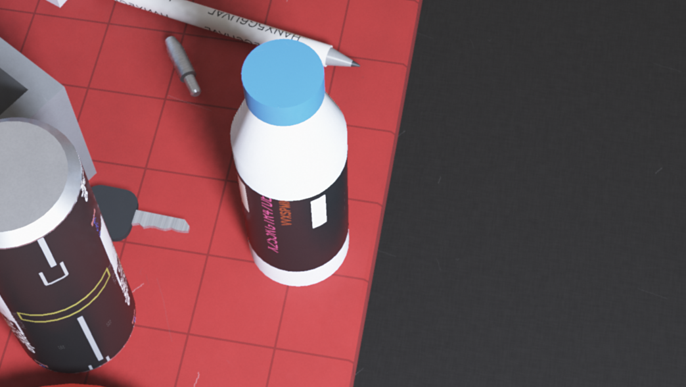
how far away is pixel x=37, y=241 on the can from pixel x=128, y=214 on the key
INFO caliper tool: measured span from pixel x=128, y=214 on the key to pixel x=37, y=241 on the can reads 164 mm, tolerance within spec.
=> 164 mm
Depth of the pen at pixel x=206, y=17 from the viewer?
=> That's 714 mm.
